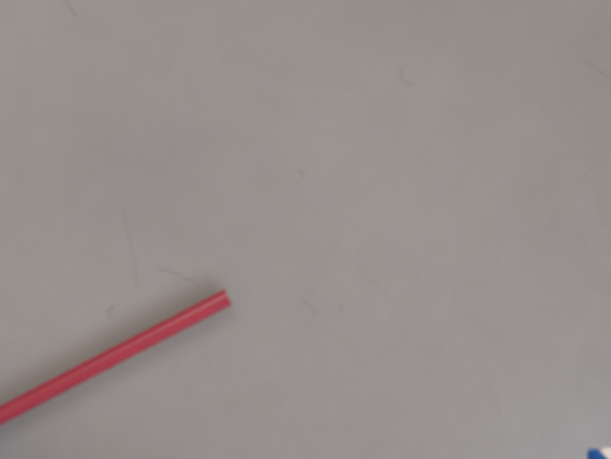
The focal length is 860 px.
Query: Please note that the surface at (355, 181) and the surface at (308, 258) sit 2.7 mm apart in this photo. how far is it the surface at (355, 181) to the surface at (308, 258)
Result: I think there's been a mix-up: it looks like 2.7 centimeters, not 2.7 mm.
